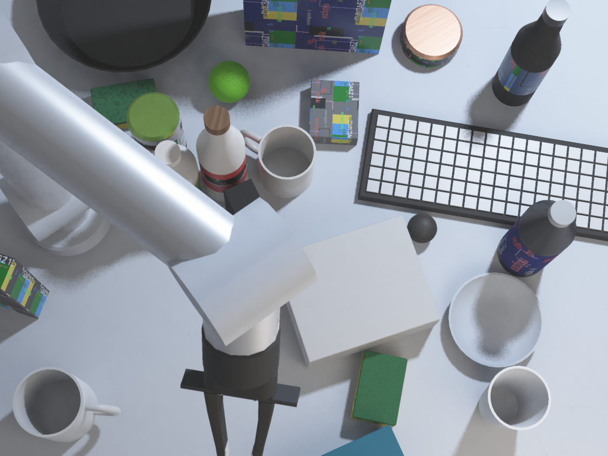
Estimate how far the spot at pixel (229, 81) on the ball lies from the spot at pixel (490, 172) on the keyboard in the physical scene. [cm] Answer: 37.4 centimetres
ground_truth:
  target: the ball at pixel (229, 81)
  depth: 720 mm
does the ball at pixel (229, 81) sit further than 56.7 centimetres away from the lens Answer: yep
